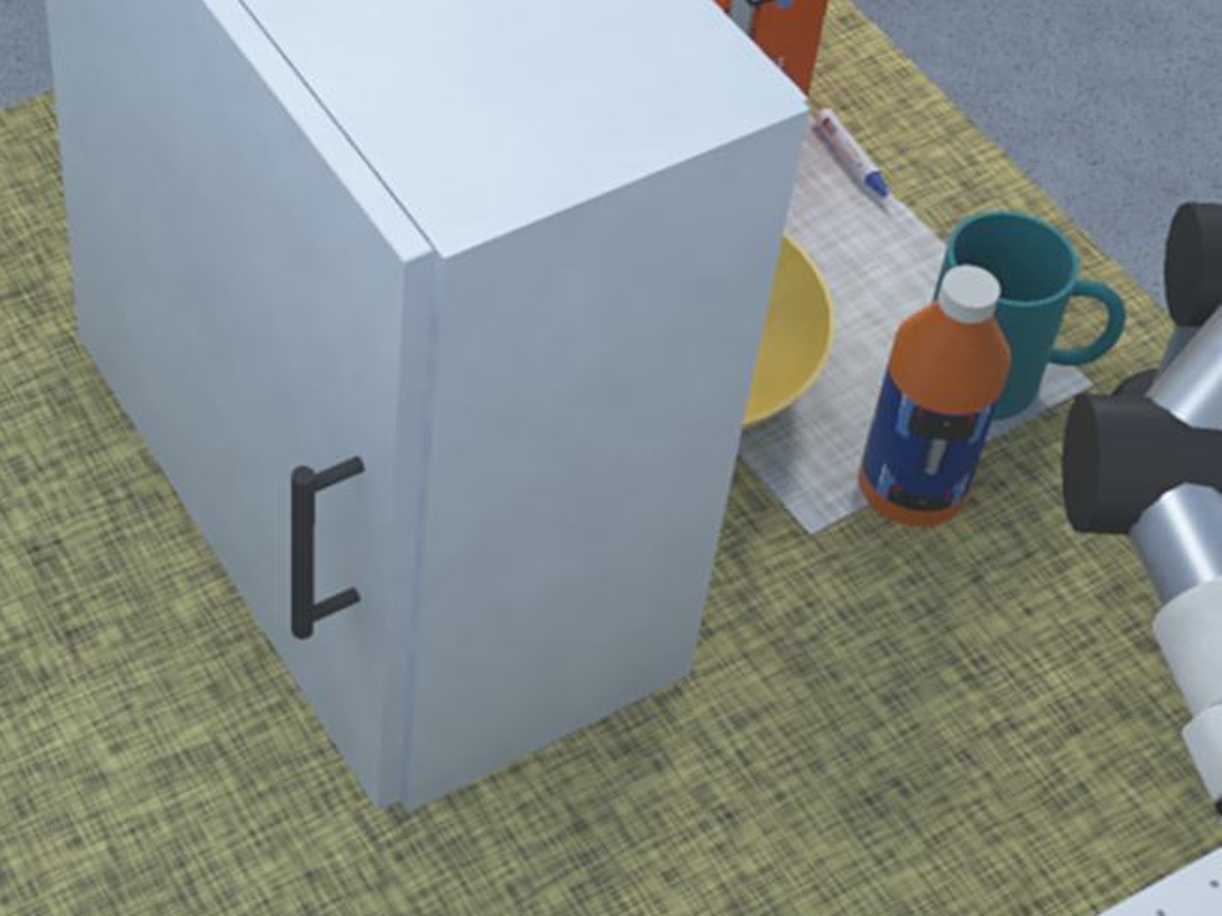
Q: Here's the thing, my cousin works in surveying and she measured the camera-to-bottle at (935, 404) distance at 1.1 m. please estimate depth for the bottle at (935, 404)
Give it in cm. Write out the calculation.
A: Depth: about 110.0 cm, as given
So the depth is 110.0 cm.
